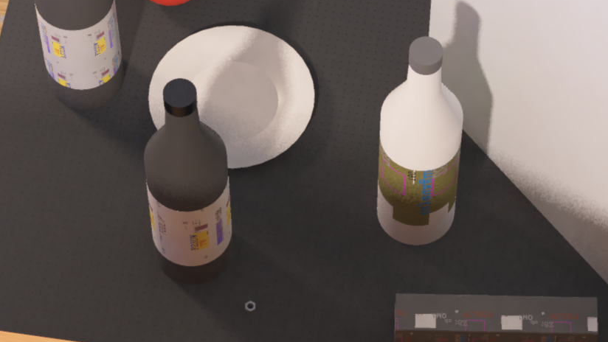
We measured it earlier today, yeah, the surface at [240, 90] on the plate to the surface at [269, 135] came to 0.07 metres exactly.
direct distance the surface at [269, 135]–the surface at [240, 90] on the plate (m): 0.07
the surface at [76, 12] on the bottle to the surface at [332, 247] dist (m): 0.38
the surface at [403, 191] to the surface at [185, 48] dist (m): 0.35
